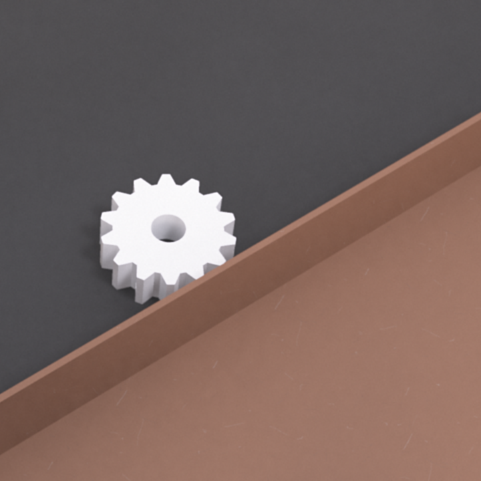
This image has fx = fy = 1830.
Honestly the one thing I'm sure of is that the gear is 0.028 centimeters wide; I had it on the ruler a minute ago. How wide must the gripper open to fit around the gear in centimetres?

That 0.028 centimeters doesn't fit this picture. I'd estimate 4.2 centimeters.

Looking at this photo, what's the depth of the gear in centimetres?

The camera is 55.6 centimeters from the gear.

